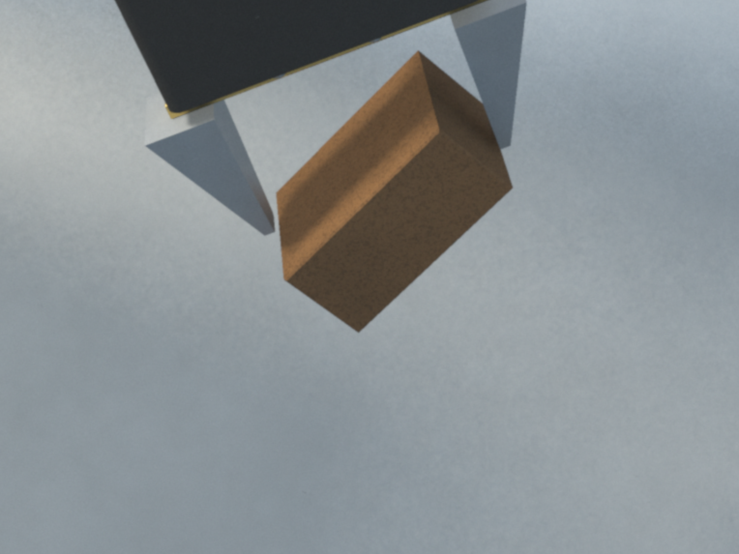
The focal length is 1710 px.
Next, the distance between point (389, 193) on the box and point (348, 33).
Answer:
5.6 centimetres
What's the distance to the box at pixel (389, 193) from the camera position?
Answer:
57.6 centimetres
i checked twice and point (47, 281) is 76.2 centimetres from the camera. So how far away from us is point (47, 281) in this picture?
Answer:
76.2 centimetres
